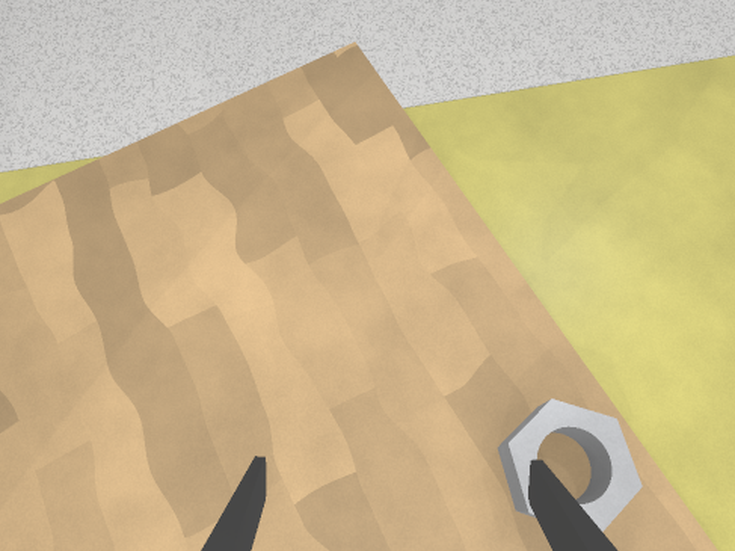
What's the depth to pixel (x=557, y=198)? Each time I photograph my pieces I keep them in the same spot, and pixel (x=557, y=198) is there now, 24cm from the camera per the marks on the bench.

24cm.

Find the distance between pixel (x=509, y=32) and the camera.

Around 103.4cm.

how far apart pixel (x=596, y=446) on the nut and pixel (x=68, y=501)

Around 18.7cm.

